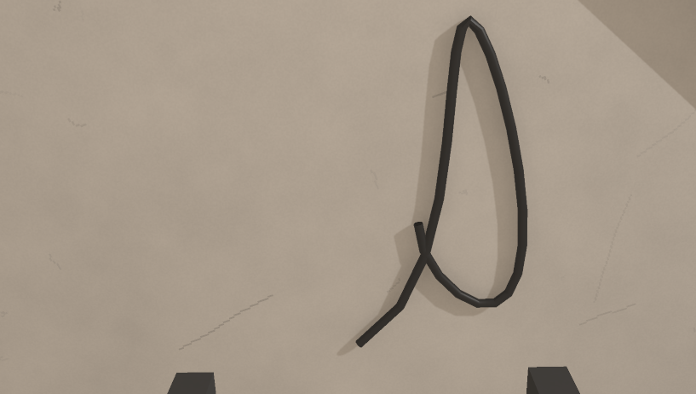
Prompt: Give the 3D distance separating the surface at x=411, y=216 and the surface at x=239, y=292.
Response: ~2.9 inches

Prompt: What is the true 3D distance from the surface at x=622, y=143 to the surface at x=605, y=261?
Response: The distance is about 1.9 inches.

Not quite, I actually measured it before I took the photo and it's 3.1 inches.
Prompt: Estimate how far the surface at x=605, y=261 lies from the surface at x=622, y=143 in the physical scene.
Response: From what you told me, 3.1 inches.

